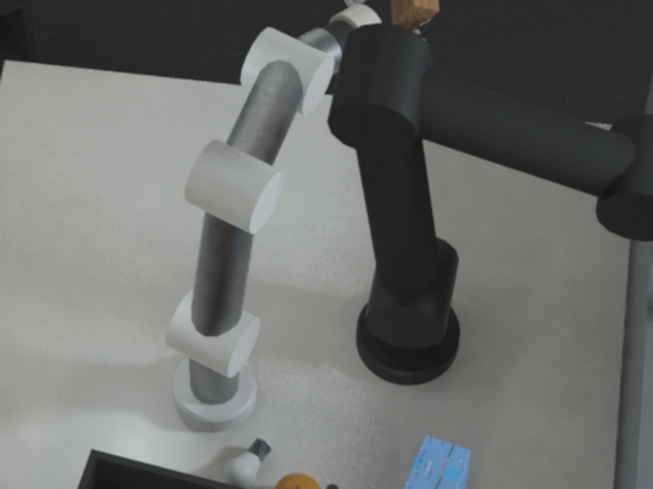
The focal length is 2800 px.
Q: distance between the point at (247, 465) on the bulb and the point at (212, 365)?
approximately 0.5 feet

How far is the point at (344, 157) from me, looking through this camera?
approximately 12.9 feet

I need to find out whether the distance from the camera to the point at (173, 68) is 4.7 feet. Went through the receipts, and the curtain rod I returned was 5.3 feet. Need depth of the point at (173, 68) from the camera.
approximately 15.6 feet

